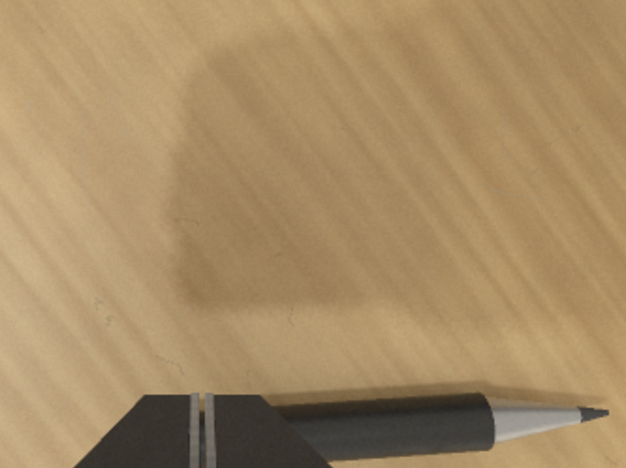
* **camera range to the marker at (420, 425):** 232 mm
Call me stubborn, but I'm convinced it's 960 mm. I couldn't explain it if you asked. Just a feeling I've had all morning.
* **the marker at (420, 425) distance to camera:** 232 mm
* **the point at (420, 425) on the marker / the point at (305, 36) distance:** 120 mm
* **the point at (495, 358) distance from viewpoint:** 254 mm
